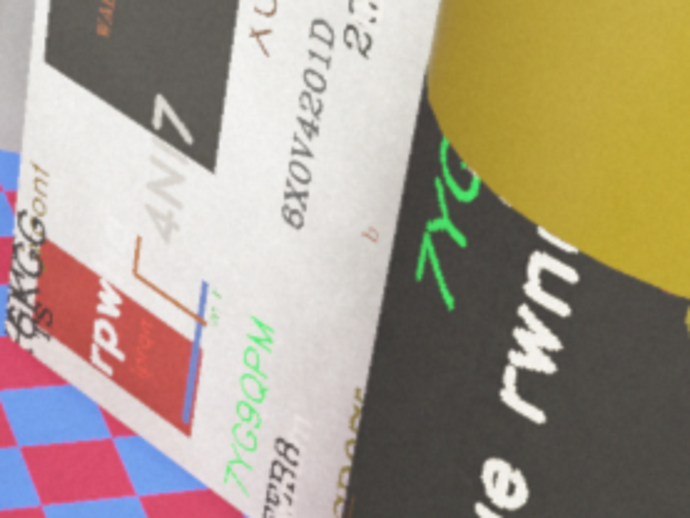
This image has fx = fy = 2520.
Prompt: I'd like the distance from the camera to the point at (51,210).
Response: 32.8cm

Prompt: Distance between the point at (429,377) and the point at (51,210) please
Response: 13.1cm

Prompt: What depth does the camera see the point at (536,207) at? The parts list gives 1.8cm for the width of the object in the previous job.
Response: 19cm

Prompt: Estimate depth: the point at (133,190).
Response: 31.5cm

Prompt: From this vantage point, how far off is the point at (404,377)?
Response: 21cm

